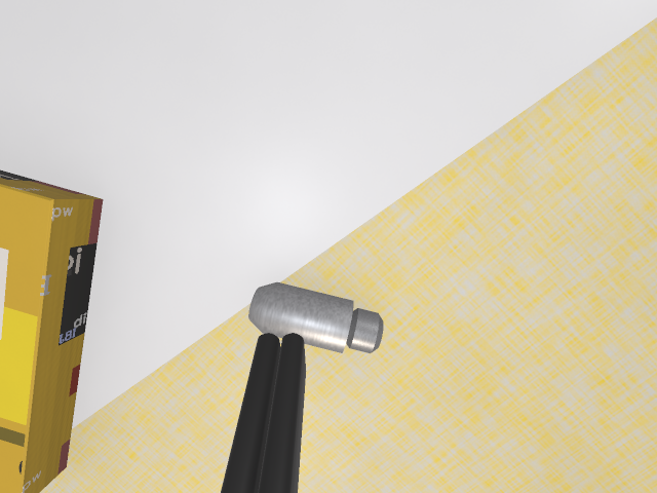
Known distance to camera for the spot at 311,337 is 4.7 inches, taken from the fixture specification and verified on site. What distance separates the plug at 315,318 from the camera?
Approximately 4.7 inches
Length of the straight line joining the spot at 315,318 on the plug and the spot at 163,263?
Approximately 3.2 inches
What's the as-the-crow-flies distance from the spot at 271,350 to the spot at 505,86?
Approximately 5.2 inches
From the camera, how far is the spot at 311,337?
4.7 inches
